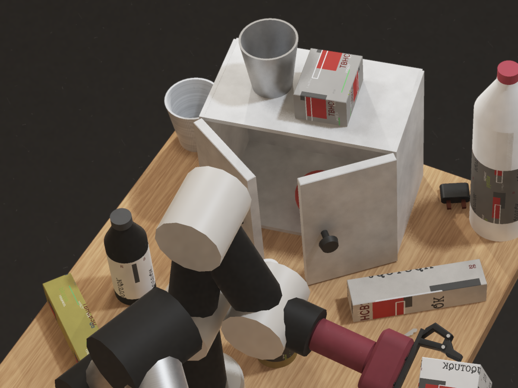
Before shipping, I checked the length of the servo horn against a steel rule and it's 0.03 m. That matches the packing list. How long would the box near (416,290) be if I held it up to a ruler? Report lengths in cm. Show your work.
Depth ≈ 232.2 cm
Edge pixels: (348, 301), (485, 279)
Size in the image = √((485 − 348)² + (301 − 279)²) = 139 px
Focal length ≈ 1670 px
Physical size = depth × size in the image / focal length = 232.2 × 139 / 1670 = 19.3 cm
